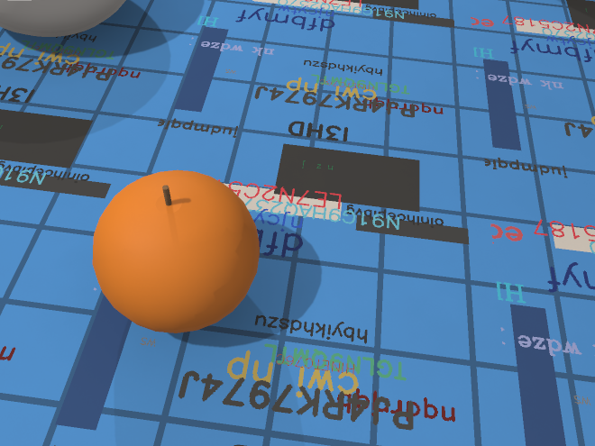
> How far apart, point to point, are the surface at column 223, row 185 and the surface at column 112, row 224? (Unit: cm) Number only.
5.1
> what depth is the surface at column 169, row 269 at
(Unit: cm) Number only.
23.6
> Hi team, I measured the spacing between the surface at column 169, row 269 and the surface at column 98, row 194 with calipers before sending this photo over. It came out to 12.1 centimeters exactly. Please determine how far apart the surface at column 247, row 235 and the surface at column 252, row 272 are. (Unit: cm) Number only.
1.8
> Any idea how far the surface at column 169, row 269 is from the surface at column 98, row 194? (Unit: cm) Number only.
12.1
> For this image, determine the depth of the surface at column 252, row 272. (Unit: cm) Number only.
26.6
